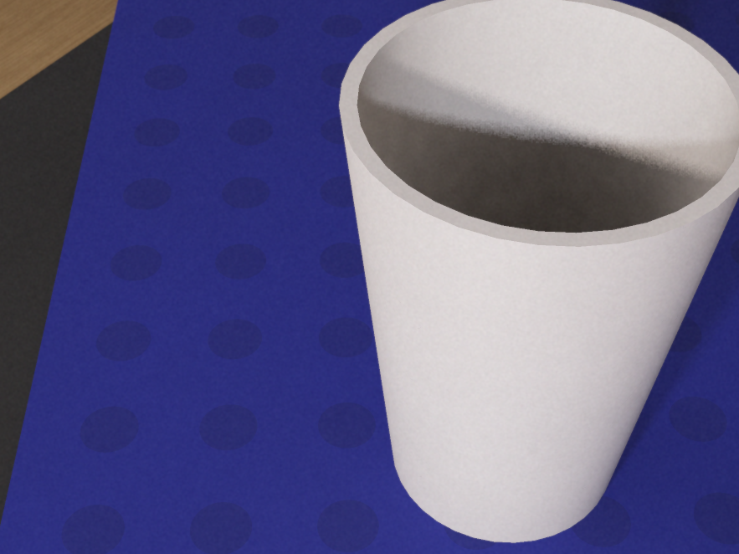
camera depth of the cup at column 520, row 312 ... 7.6 inches
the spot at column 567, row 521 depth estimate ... 10 inches
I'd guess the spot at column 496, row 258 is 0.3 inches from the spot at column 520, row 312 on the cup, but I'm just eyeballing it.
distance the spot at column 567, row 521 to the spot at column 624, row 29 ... 4 inches
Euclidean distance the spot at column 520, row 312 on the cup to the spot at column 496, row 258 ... 0.5 inches
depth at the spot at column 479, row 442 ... 8.9 inches
